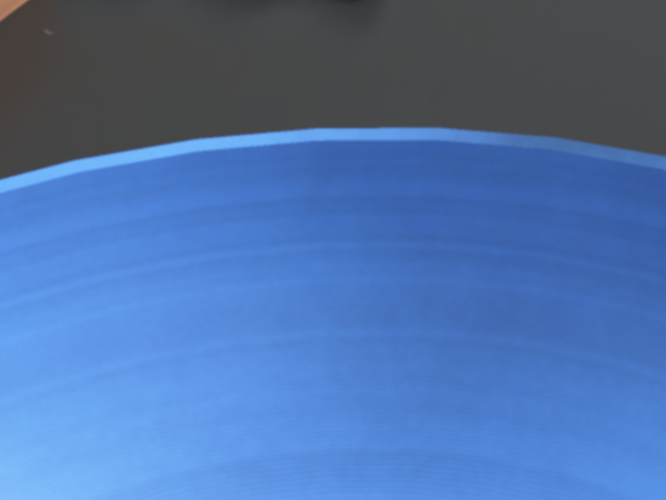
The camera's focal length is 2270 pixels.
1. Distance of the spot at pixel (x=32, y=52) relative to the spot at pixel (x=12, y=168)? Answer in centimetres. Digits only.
4
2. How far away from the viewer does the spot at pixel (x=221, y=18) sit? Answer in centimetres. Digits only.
39.9
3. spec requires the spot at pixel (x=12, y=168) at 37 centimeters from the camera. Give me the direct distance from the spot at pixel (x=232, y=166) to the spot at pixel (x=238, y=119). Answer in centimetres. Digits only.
9
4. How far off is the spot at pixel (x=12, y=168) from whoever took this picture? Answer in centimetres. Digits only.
35.9
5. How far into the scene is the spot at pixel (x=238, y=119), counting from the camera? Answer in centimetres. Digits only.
36.7
